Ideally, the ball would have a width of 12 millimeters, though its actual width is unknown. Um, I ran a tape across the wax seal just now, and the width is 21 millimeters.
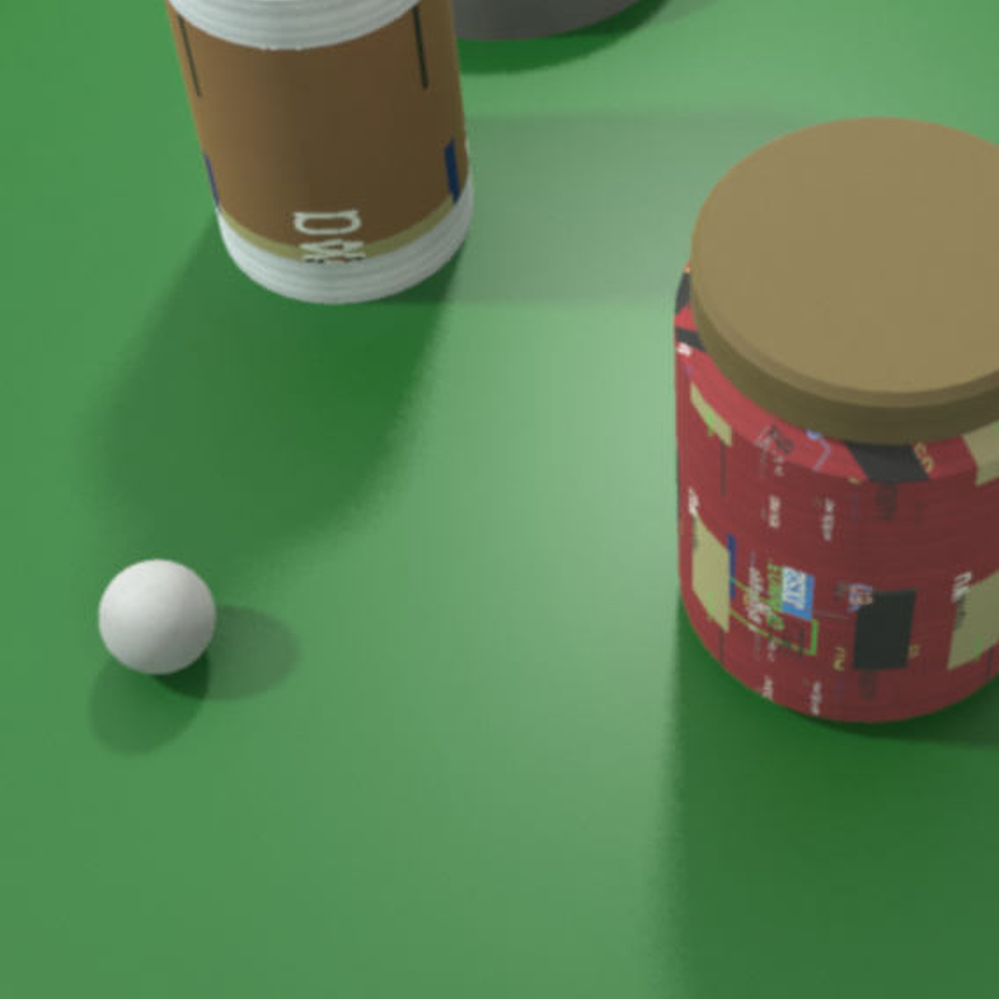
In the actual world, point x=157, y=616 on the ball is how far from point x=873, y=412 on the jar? 173 millimeters.
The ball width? 24 millimeters.
